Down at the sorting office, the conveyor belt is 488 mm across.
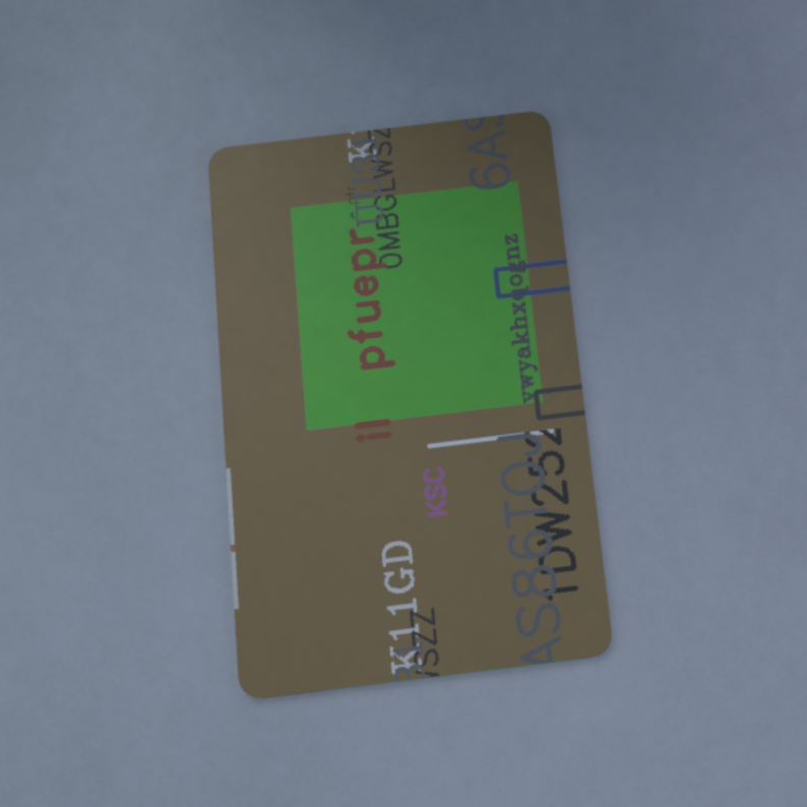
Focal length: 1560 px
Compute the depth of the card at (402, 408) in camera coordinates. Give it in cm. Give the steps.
Real span ≈ 5.4 cm
Edges: (223, 425), (581, 382)
Span in pixels = √((581 − 223)² + (425 − 382)²) = 361 px
Distance = focal length × real span / span in pixels = 1560 × 5.4 / 361 = 23.3 cm
